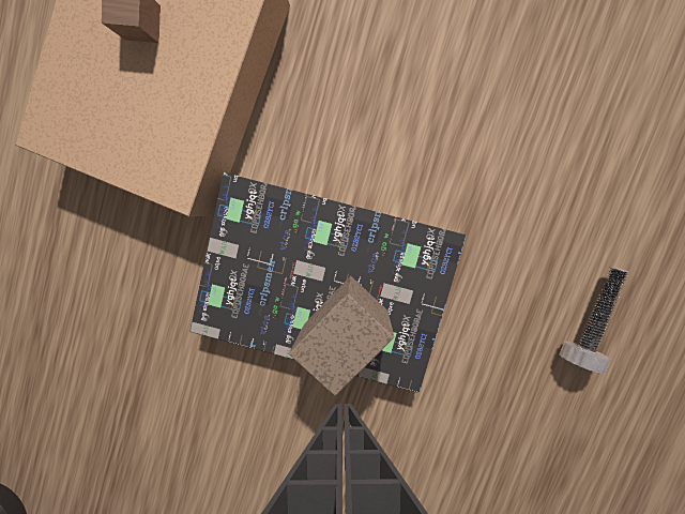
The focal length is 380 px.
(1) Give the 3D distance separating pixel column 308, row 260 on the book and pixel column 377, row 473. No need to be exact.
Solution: Around 22 centimetres, point to point.
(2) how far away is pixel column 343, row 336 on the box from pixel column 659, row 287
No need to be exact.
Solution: About 31 centimetres, straight-line.
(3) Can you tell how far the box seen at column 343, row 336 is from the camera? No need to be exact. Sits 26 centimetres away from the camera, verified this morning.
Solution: You said it's 26 centimetres.
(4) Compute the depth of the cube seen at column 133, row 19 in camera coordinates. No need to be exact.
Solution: That's 26 centimetres.
